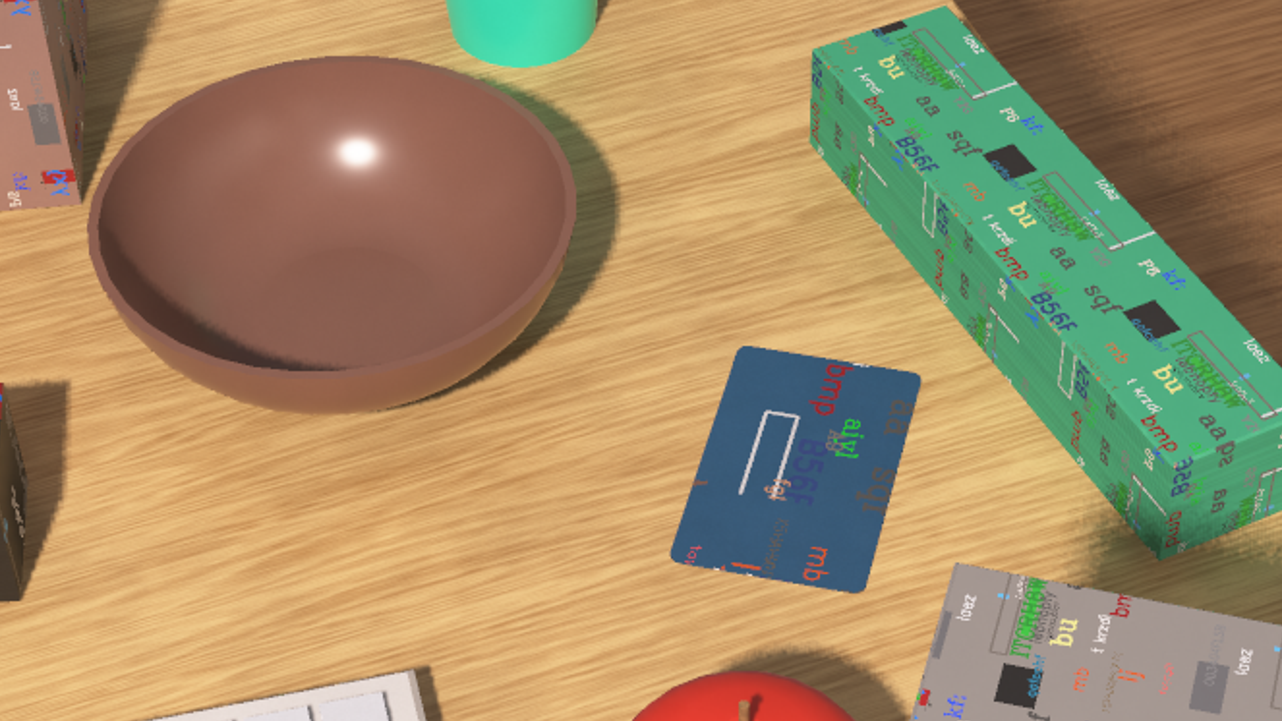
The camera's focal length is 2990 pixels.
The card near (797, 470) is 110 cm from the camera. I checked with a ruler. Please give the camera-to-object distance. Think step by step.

Depth = 110.0 cm (your figure)
There's nothing to calculate: the depth is 110.0 cm.
